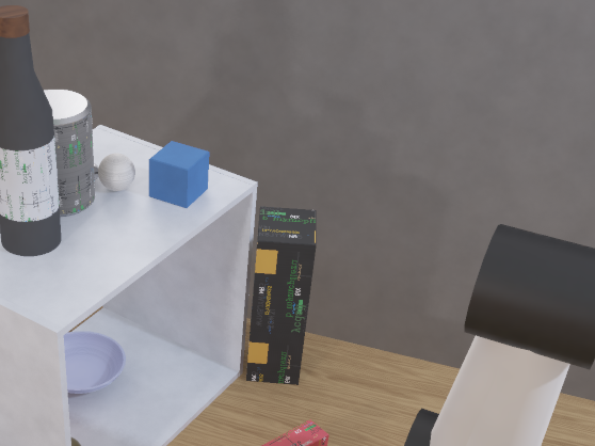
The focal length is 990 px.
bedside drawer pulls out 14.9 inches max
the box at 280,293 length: 8.7 inches
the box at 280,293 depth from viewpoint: 45.7 inches
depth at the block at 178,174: 40.2 inches
